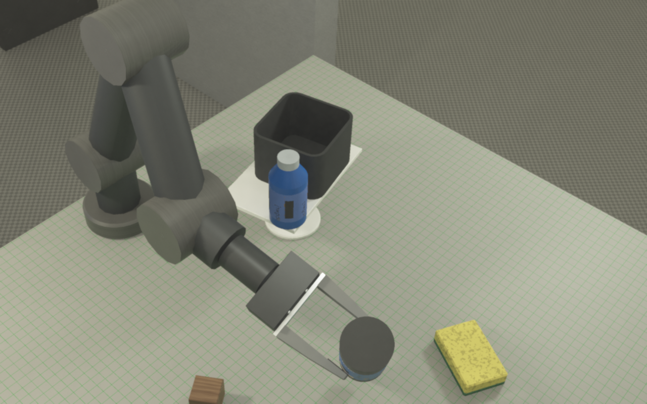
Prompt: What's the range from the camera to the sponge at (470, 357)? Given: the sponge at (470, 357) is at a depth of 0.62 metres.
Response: 0.62 metres.

